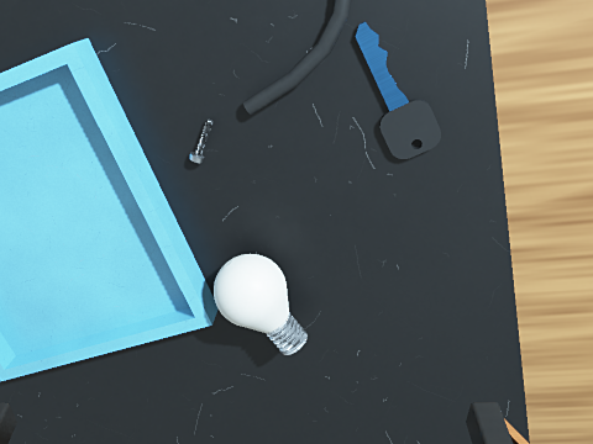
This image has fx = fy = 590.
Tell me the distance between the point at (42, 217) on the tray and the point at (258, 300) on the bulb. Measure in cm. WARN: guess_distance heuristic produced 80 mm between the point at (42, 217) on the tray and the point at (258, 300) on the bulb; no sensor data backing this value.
10.2 centimeters
